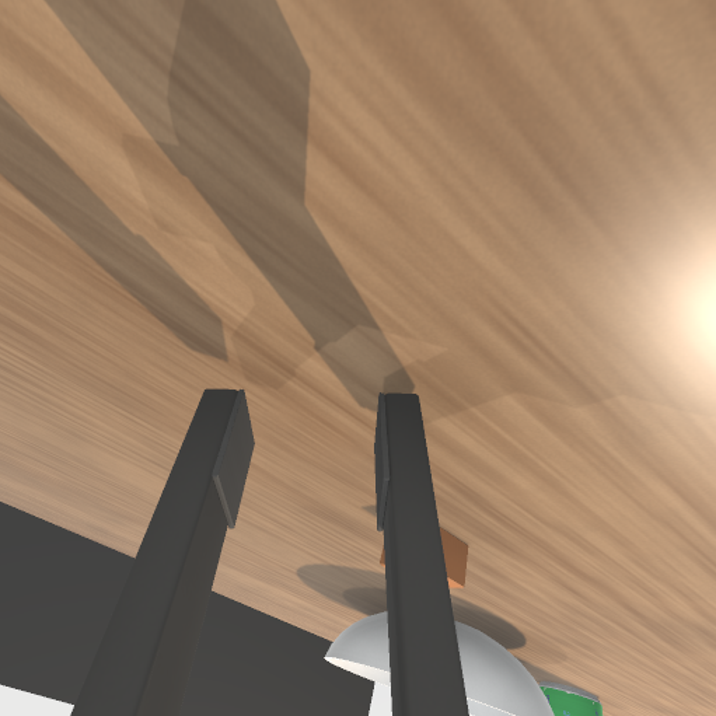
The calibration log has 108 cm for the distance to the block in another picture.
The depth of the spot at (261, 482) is 19 cm.
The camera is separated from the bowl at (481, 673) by 24 cm.
